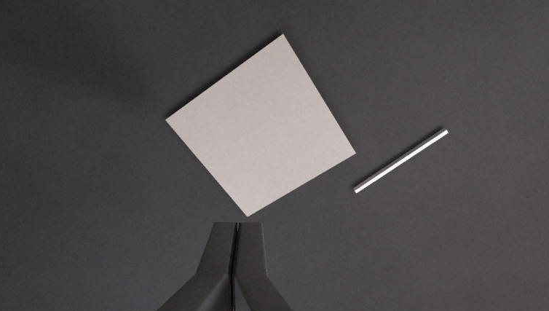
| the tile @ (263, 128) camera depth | 21 cm. |
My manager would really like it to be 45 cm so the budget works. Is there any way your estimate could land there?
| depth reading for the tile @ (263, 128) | 21 cm. |
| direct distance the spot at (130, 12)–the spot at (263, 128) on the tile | 11 cm. |
